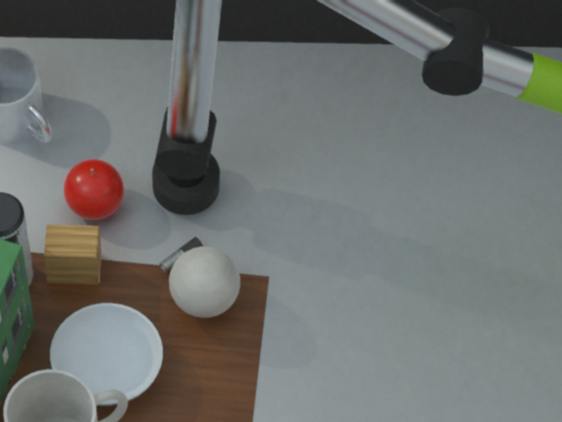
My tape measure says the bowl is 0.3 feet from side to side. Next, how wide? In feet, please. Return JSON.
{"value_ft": 0.3}
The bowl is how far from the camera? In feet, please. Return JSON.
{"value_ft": 5.4}
